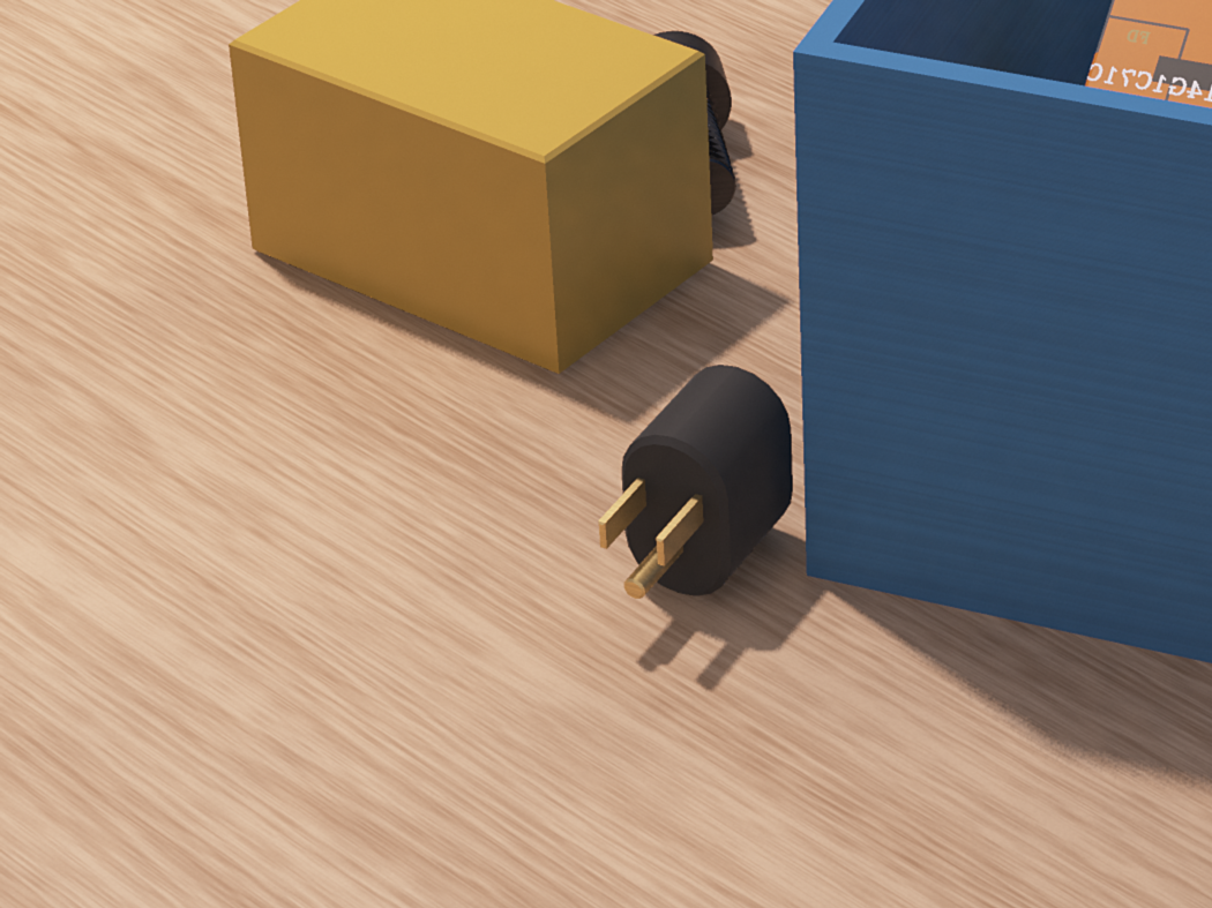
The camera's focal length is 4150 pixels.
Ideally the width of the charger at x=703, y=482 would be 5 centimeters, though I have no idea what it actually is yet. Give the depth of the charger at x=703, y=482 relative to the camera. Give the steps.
Real size ≈ 4.3 cm
Endpoints: (637, 561), (778, 396)
Size in the image = √((778 - 637)² + (561 - 396)²) = 217 px
Distance from the camera = focal length · real size / size in the image = 4150 · 4.3 / 217 = 82.2 cm
